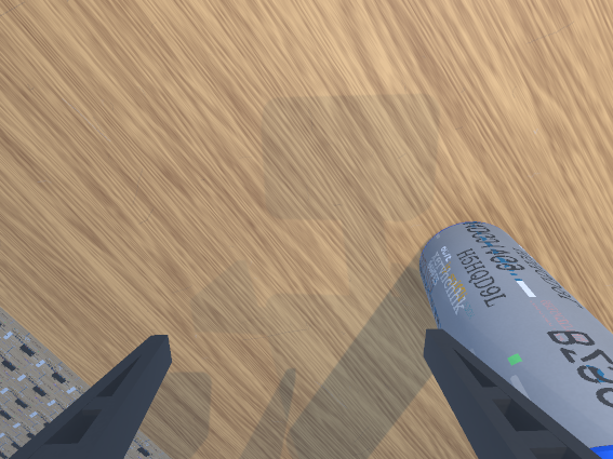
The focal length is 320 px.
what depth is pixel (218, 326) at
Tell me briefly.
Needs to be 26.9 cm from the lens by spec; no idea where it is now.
In camera coordinates, pixel (218, 326) has a depth of 24.3 cm.
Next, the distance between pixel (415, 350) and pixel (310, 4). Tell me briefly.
The distance from pixel (415, 350) to pixel (310, 4) is 21.5 cm.
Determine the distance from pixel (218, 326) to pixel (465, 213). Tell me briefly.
The straight-line distance between pixel (218, 326) and pixel (465, 213) is 18.5 cm.
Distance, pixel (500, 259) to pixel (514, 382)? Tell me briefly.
As the crow flies, pixel (500, 259) to pixel (514, 382) is 6.2 cm.
